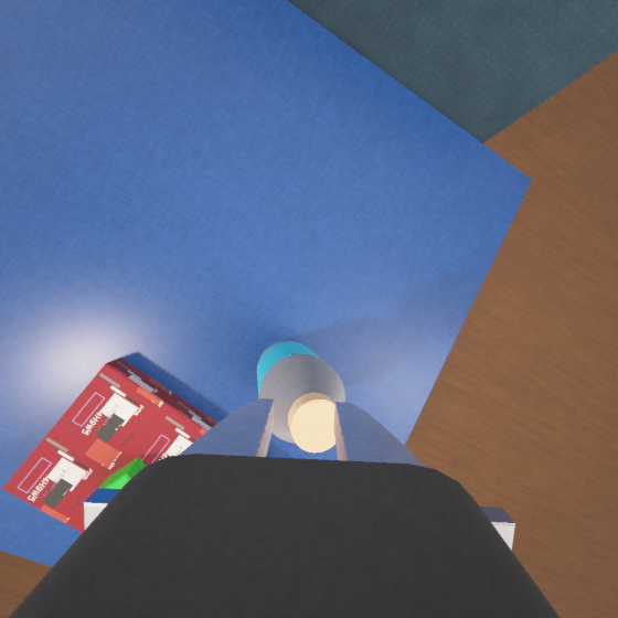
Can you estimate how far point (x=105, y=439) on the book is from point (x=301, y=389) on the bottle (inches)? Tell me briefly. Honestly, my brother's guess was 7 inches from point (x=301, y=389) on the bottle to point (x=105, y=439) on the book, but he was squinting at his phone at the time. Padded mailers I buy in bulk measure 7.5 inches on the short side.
Straight line: 7.6 inches.
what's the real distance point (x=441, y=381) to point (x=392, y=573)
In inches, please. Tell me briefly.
Estimated: 53 inches.
